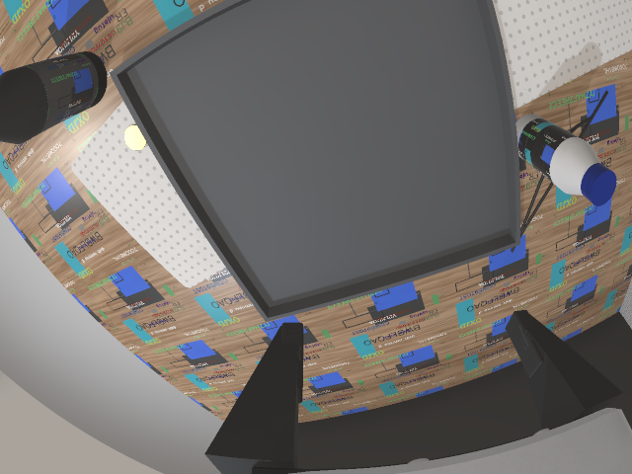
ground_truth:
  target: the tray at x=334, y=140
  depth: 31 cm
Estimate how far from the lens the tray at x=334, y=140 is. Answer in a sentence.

I'll go with the given 31 cm.

